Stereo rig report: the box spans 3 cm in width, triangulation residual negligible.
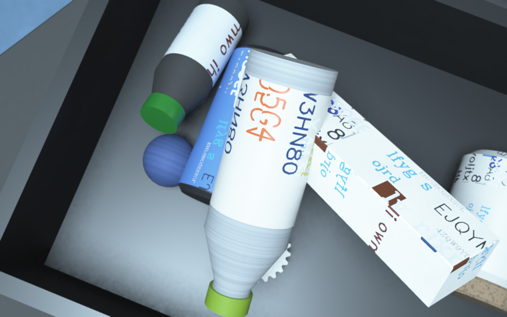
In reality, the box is 3 cm wide.
